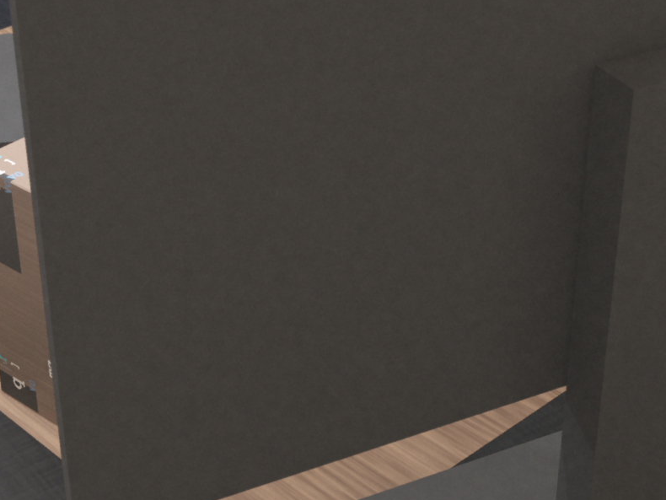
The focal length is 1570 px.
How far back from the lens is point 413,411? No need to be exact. 67 cm
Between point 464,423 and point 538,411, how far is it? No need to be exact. 4 cm
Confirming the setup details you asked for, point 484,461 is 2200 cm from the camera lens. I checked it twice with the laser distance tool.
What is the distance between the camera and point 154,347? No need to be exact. 59 cm
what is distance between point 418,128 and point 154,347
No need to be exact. 13 cm
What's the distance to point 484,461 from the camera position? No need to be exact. 2200 cm can't be right. It looks like about 83 cm.
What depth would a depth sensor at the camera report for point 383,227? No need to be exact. 61 cm
